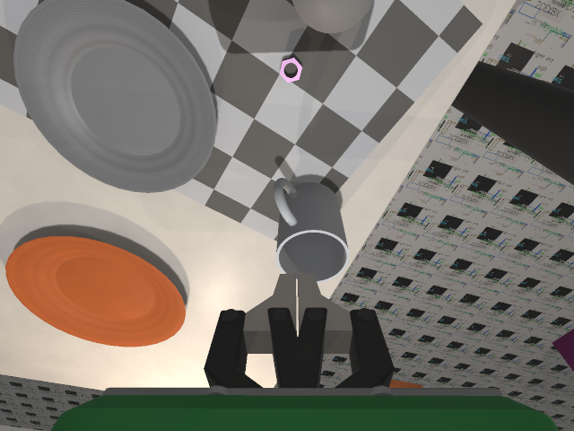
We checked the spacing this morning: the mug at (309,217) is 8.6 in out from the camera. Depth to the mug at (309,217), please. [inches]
8.6 in.

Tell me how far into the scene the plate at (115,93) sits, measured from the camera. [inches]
Approx. 8.6 in.

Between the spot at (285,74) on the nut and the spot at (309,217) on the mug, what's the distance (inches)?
Approx. 4 in.

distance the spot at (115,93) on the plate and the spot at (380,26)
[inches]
Approx. 7.7 in.

